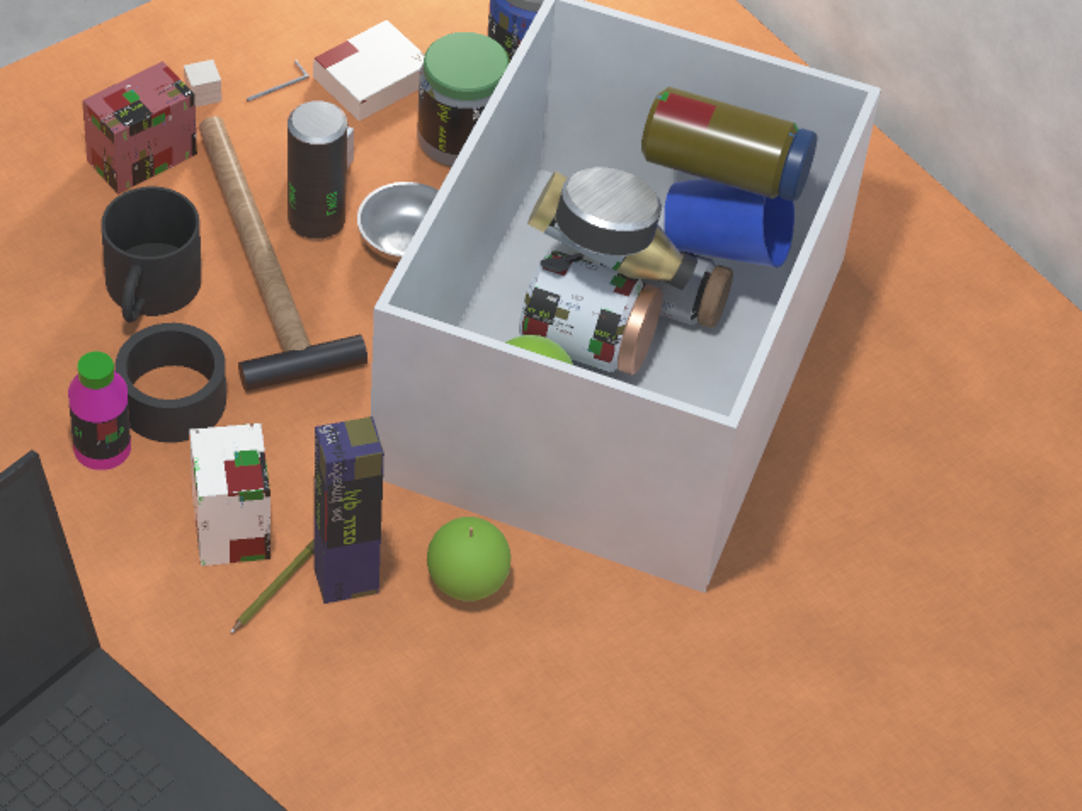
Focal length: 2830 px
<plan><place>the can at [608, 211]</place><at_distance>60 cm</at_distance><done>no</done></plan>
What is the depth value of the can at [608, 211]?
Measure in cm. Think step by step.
Physical span ≈ 8.3 cm
Endpoints: (560, 200), (658, 224)
Span in pixels = √((658 - 560)² + (224 - 200)²) = 101 px
Depth = focal length · physical span / span in pixels = 2830 · 8.3 / 101 = 232.6 cm
